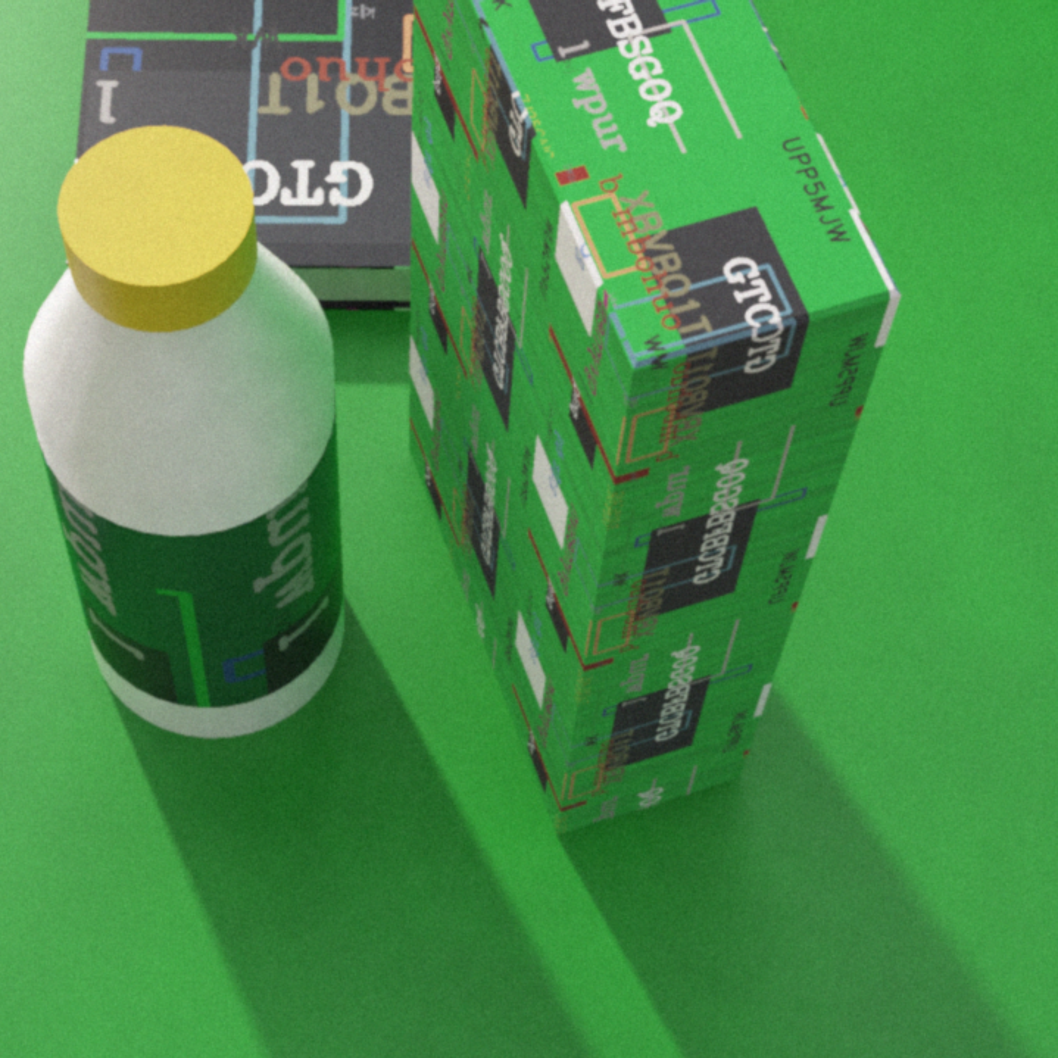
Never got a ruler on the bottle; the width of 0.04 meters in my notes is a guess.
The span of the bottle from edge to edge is 0.05 meters.
